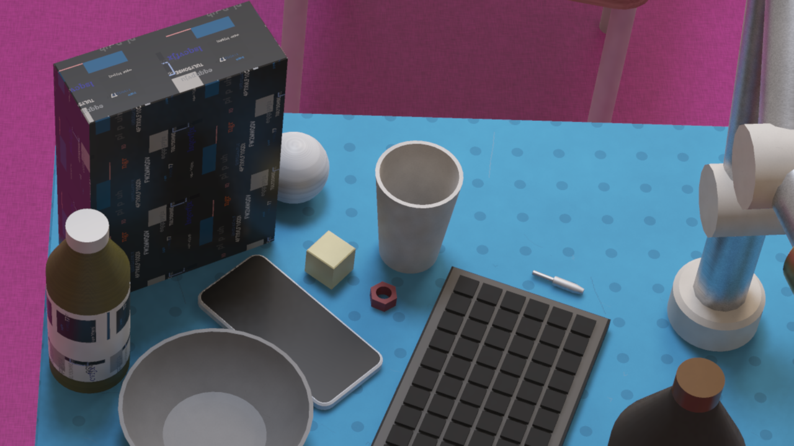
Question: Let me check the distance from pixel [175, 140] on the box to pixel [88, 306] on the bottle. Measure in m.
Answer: Around 0.14 m.

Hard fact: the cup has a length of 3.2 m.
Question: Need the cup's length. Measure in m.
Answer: I think there's been a mix-up: it looks like 0.1 m, not 3.2 m.

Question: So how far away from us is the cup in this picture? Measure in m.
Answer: Around 1.97 m.

